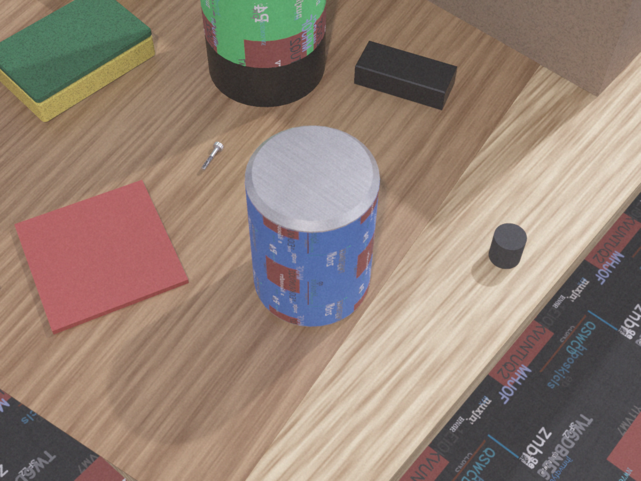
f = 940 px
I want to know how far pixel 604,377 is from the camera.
131.3 cm
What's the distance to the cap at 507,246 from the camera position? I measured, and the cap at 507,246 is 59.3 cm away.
59.3 cm
